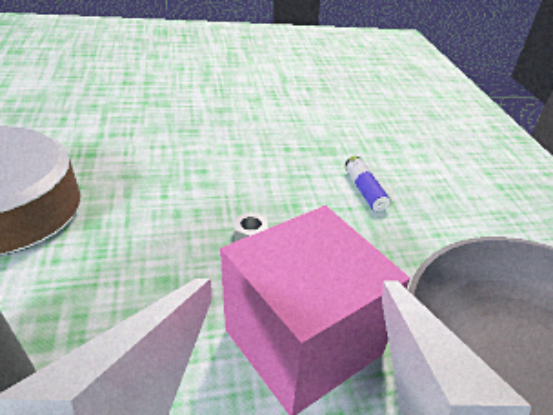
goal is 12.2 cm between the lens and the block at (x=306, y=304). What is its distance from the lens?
16.7 cm
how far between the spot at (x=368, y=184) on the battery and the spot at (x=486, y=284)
10.5 cm
